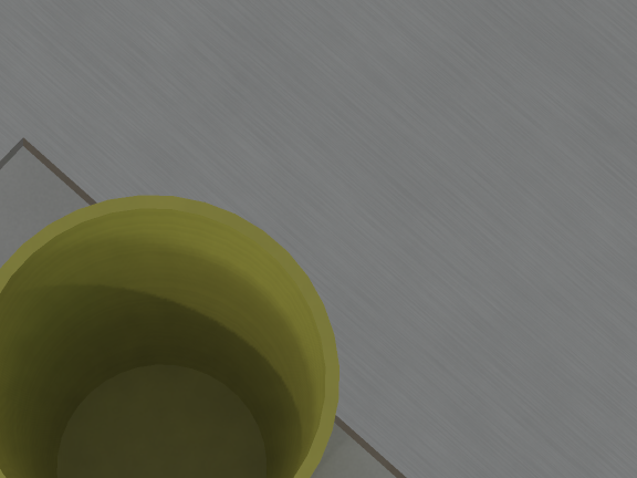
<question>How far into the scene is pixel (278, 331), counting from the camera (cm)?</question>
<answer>The camera is 81.5 centimeters from pixel (278, 331).</answer>
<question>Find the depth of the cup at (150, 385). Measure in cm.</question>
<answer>About 88 centimeters from the camera.</answer>
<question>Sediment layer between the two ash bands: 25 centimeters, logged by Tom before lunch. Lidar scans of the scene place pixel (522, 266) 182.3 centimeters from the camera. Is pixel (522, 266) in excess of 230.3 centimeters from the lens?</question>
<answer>no</answer>
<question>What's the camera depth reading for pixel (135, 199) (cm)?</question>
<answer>The depth is 80.1 centimeters.</answer>
